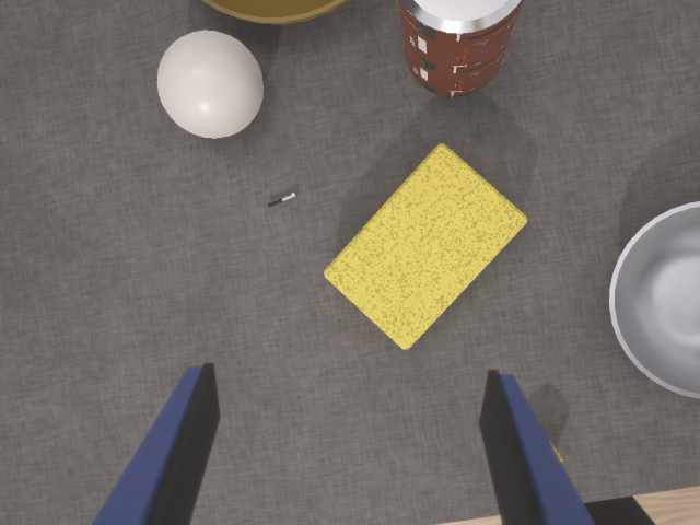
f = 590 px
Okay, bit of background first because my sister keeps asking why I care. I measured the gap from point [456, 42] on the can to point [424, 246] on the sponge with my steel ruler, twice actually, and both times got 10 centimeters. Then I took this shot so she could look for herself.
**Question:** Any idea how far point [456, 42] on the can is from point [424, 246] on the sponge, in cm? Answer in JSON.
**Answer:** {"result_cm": 10}

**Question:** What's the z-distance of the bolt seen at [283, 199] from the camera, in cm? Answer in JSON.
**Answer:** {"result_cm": 32.5}

